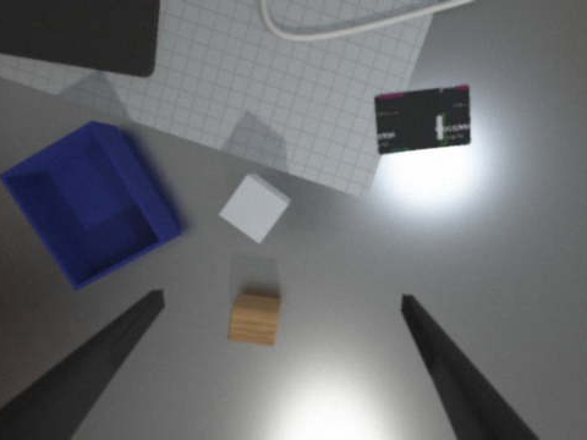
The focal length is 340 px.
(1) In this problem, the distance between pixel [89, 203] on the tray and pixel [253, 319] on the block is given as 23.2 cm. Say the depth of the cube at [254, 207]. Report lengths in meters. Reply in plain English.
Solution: 0.343 m.
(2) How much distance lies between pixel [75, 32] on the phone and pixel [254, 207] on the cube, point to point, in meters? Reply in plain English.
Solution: I get 0.265 m.
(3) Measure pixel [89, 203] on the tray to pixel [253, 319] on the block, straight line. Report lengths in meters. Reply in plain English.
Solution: According to the information above, 0.232 m.
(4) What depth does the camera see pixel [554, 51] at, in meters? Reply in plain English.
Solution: 0.352 m from the camera.
